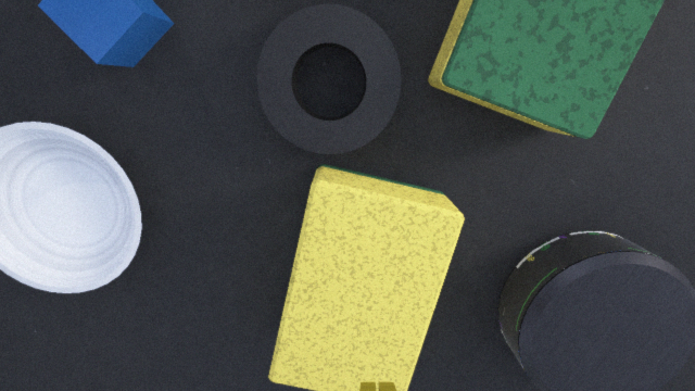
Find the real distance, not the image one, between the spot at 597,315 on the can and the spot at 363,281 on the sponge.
0.109 metres.
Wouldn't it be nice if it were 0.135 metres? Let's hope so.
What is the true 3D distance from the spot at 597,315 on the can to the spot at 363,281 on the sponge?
0.109 metres.
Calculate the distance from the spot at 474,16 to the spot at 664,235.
0.159 metres.
